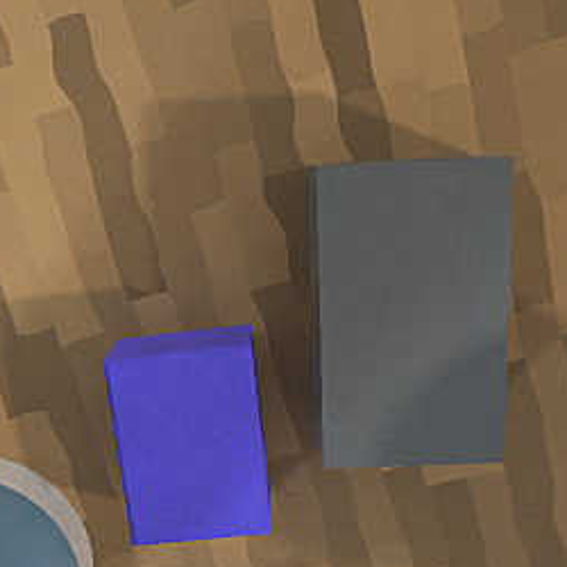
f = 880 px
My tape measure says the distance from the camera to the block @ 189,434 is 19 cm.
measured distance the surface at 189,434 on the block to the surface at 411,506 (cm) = 7
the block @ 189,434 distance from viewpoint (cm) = 19
